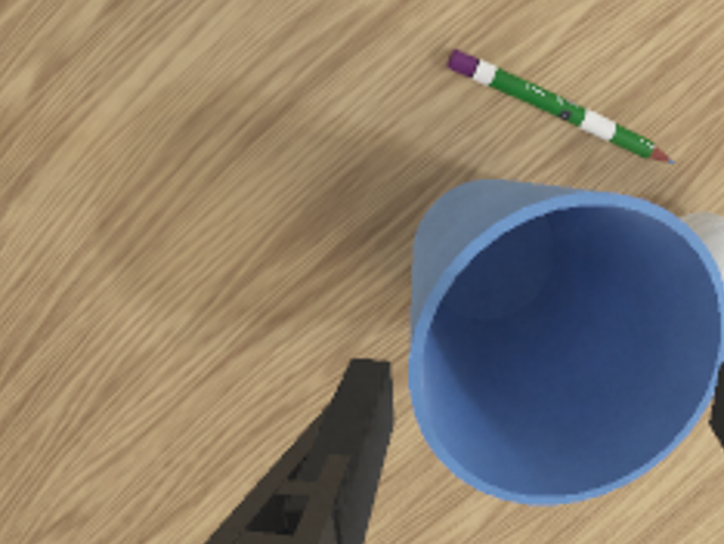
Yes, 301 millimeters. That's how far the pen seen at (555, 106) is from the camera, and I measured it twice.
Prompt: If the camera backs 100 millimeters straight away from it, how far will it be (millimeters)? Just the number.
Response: 401

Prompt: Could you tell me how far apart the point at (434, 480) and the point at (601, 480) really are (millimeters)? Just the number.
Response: 173

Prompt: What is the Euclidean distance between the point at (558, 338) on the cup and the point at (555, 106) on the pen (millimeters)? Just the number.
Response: 117

